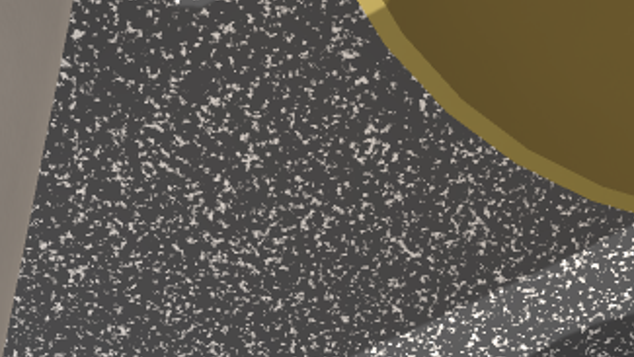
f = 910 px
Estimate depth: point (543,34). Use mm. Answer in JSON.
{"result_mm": 147}
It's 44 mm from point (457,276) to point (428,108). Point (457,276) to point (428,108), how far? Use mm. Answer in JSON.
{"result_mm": 44}
